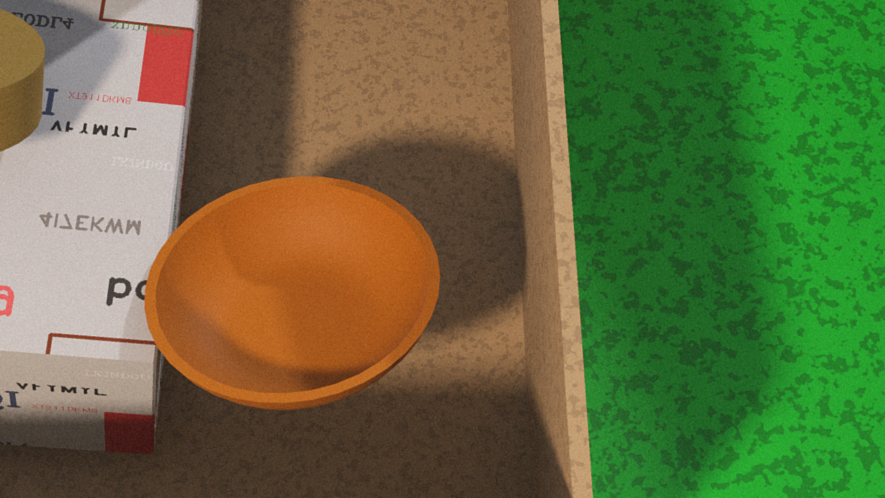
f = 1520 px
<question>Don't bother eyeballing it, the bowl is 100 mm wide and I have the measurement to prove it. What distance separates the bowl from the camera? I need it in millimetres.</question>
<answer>~545 mm</answer>
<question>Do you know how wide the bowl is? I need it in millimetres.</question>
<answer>100 mm</answer>
